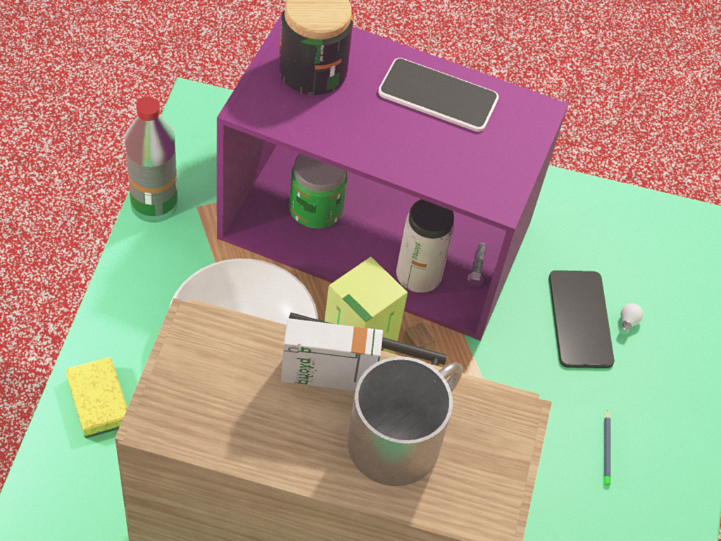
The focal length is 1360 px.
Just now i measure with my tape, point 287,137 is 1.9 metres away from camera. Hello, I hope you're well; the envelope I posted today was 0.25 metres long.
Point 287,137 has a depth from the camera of 1.9 metres.
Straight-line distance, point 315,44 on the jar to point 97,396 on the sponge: 0.59 metres.
